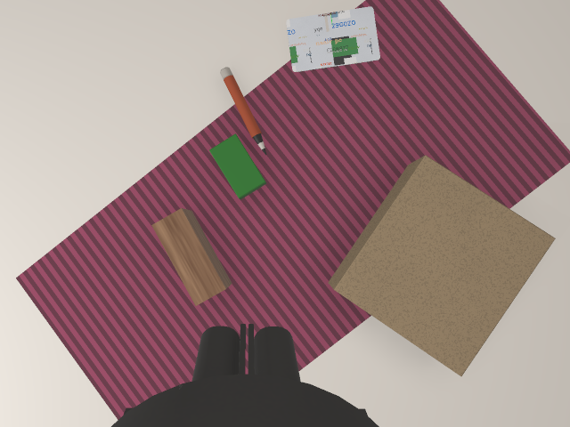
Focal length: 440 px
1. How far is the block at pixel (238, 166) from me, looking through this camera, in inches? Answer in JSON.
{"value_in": 16.3}
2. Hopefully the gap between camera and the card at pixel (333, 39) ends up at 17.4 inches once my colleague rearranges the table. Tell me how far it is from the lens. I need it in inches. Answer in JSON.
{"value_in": 17.2}
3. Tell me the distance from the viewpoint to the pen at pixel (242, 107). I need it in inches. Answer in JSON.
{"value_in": 16.7}
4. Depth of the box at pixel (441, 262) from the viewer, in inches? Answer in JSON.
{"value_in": 14.7}
